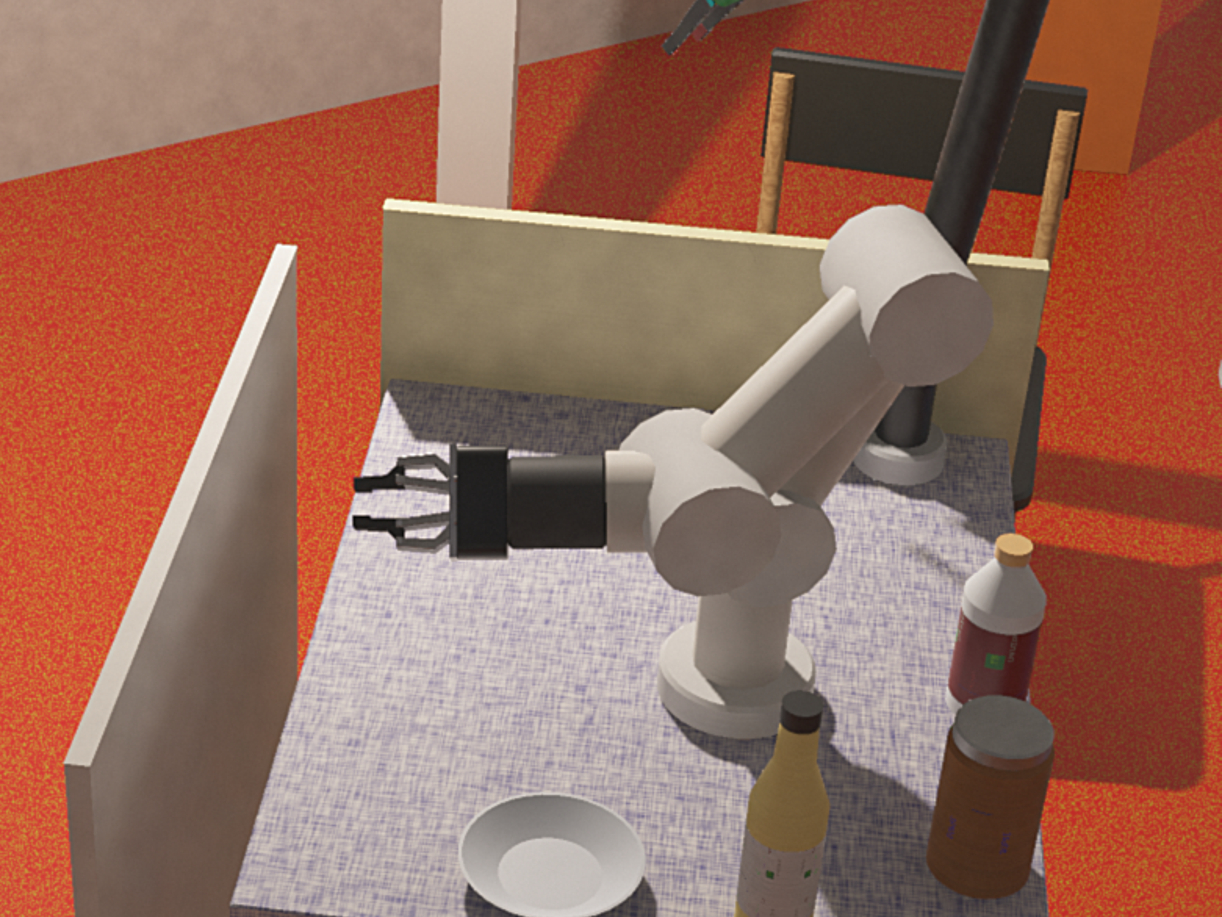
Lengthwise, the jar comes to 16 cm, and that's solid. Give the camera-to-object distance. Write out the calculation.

Real size ≈ 16.0 cm, as given
Edges: (970, 897), (1010, 699)
Apparent size = √((1010 - 970)² + (897 - 699)²) = 202 px
Focal length ≈ 2520 px
Depth = focal length × real size / apparent size = 2520 × 16.0 / 202 = 199.6 cm
